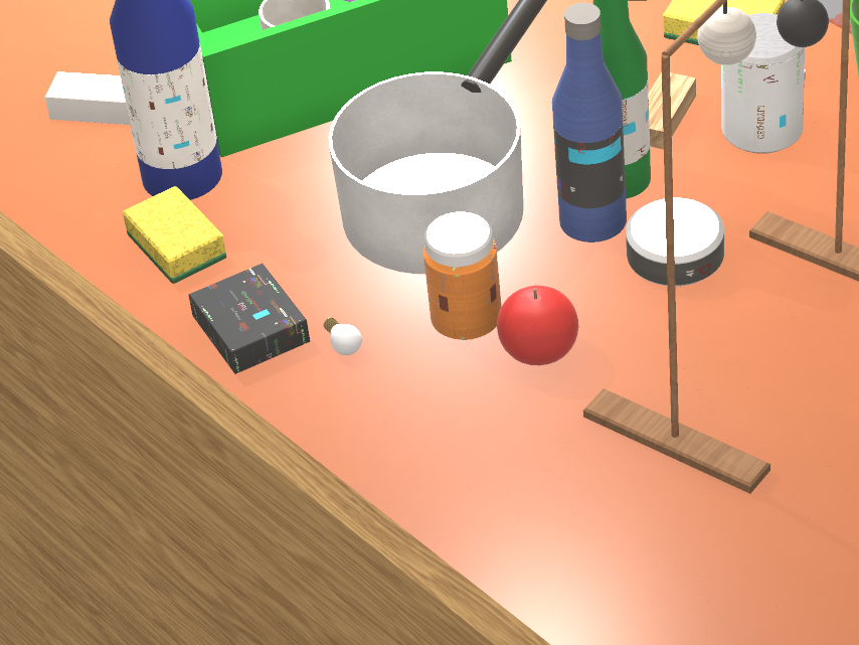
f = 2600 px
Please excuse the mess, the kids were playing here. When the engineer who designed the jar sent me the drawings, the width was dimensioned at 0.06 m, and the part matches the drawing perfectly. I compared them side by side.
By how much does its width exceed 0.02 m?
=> 0.04 m
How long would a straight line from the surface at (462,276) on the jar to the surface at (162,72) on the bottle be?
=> 0.34 m
